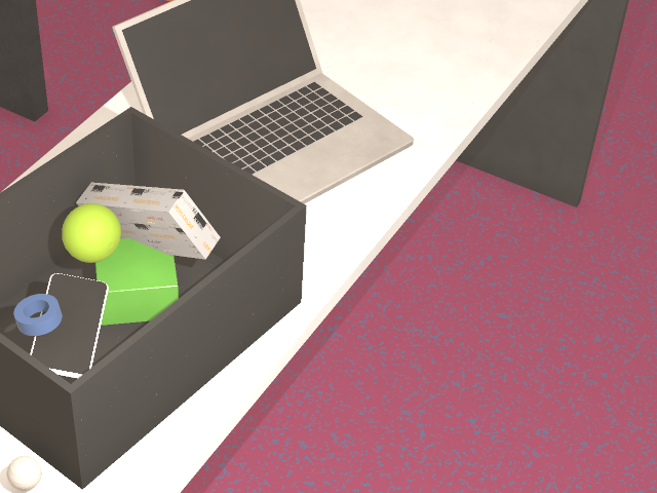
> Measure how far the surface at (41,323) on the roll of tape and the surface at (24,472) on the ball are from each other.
0.18m.
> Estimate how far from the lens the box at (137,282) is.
1.7m.
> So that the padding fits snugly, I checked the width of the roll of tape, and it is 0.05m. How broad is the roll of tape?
0.05m.
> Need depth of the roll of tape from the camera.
1.53m.
